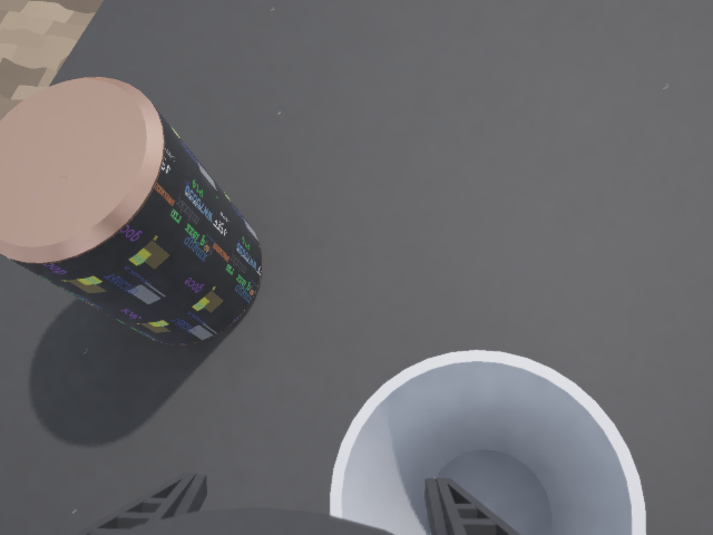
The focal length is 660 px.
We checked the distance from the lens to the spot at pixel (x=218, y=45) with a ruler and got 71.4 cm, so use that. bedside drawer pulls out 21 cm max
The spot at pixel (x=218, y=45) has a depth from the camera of 71.4 cm.
